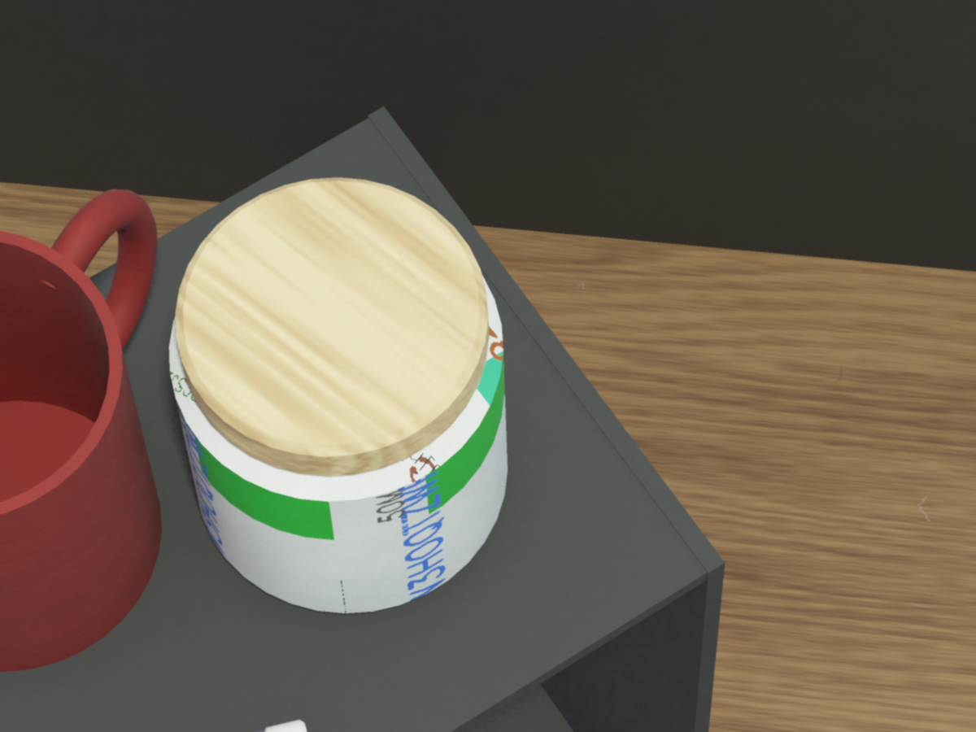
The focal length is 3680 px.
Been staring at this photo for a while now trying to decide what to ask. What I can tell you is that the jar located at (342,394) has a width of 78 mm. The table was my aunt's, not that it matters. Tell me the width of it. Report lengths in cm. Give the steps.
Real span ≈ 7.8 cm, as given
Answer: 7.8 cm
